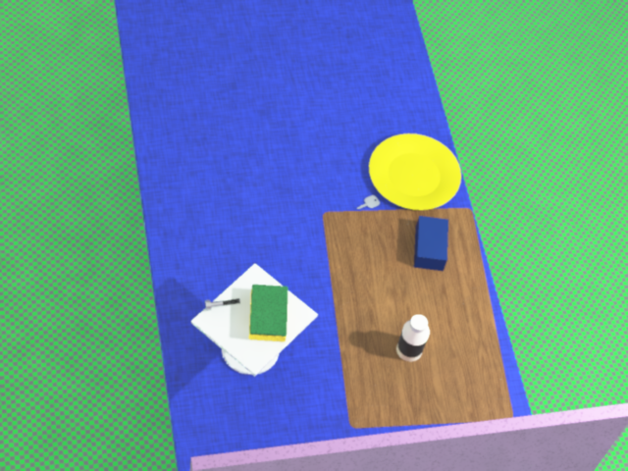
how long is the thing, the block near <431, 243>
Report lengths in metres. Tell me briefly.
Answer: Estimated 0.1 m.
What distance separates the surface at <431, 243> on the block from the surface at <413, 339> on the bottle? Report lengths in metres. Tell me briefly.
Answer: My estimate is 0.24 m.
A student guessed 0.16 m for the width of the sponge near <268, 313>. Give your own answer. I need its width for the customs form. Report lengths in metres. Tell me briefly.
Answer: It measures about 0.06 m.
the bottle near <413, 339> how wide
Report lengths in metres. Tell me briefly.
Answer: I'd put it at 0.05 m.
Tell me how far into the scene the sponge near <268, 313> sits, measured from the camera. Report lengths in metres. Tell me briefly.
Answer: About 2.33 m.
